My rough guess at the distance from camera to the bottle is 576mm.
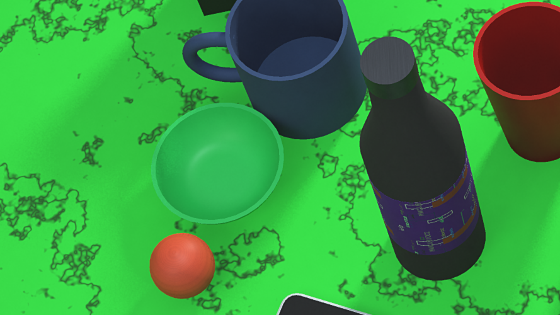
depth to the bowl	1357mm
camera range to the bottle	1156mm
